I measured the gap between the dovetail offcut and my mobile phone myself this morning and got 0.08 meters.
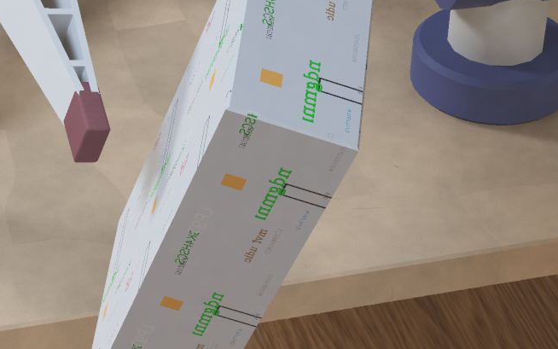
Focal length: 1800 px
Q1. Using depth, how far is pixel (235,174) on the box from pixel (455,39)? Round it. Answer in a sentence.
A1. It's about 0.71 meters.

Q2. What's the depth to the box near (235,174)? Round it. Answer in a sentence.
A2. Its depth is about 0.53 meters.

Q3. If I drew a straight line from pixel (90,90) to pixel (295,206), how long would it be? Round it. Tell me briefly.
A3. Looks like 0.1 meters.

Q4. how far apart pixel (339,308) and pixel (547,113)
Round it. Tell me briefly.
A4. Just about 0.23 meters.

